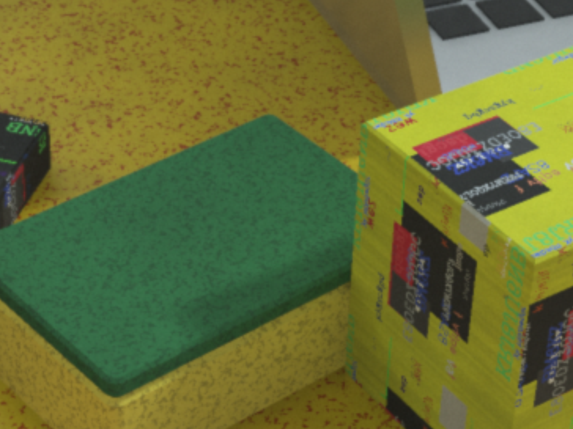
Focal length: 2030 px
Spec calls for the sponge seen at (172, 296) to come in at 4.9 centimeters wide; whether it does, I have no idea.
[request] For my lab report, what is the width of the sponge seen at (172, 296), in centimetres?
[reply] 9.4
